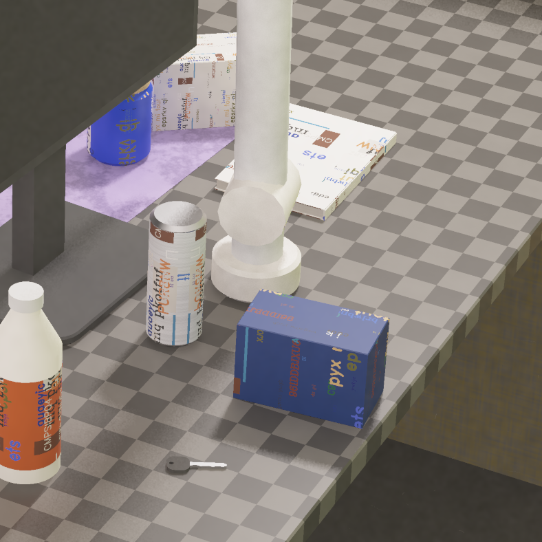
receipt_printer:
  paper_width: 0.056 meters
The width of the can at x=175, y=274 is 0.05 meters.
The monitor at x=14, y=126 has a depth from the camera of 2.71 meters.
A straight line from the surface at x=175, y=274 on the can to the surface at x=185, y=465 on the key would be 0.21 meters long.
